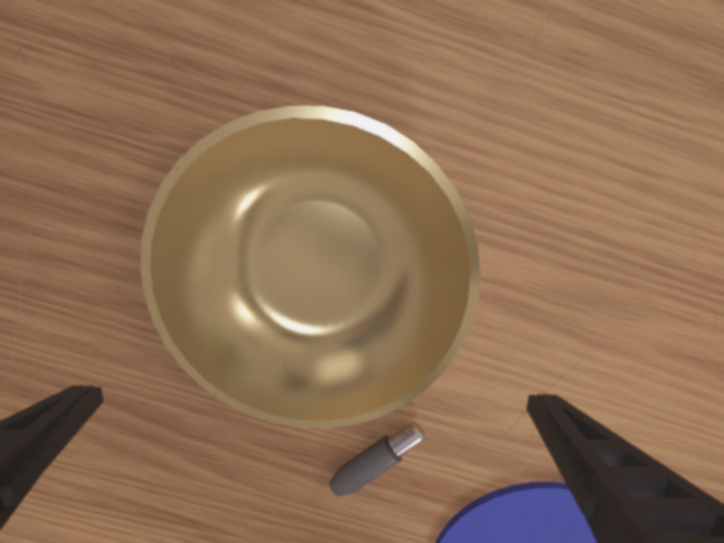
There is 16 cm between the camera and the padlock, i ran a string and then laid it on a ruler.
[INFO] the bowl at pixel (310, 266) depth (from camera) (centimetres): 17.2
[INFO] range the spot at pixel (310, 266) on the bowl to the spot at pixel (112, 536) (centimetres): 16
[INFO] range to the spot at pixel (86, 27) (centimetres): 15.3
